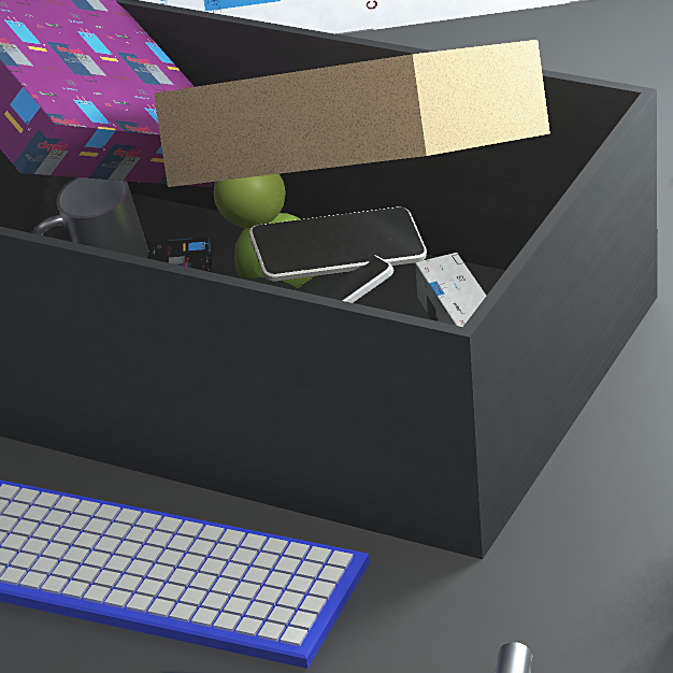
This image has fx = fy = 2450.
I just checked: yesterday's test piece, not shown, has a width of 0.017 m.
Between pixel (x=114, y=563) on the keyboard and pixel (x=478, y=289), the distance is 0.4 m.
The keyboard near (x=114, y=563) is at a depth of 2 m.
